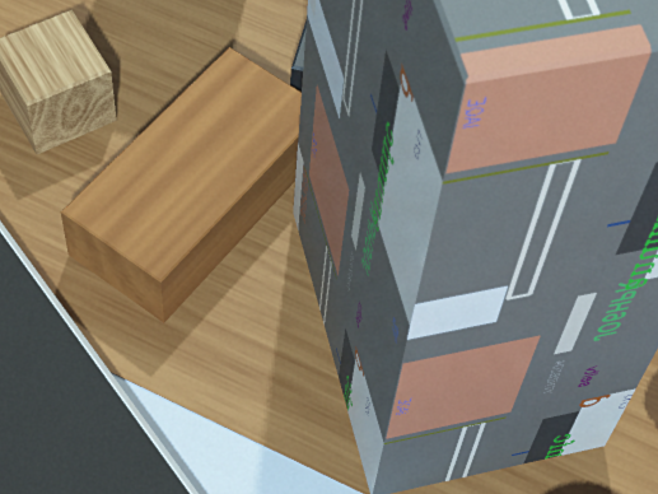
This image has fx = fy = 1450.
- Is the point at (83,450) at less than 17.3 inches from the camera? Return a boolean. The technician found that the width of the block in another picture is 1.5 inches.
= true
